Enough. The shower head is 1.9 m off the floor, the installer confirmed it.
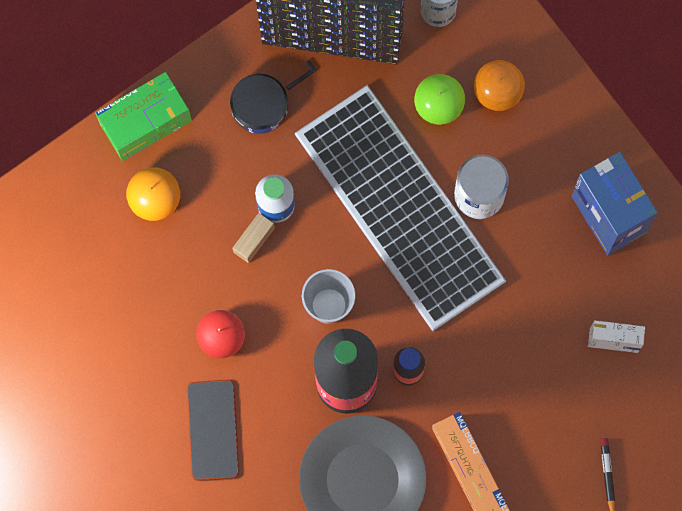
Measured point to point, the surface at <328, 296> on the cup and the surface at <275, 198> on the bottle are 0.18 m apart.
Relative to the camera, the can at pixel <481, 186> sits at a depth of 3.81 m.
